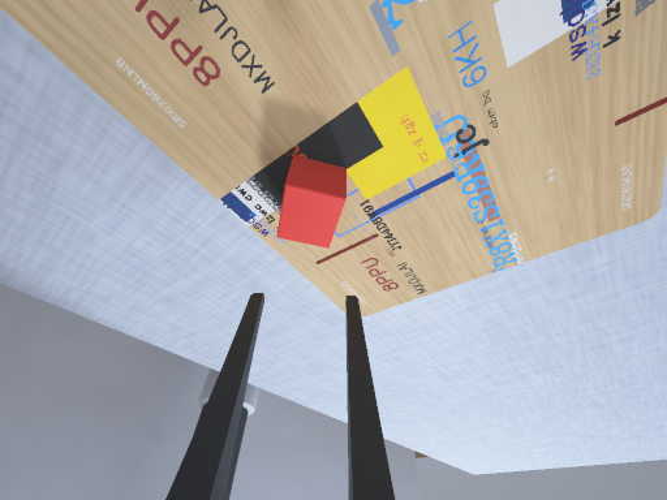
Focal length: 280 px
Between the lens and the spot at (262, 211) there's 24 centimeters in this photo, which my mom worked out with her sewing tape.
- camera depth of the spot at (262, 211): 24 centimeters.
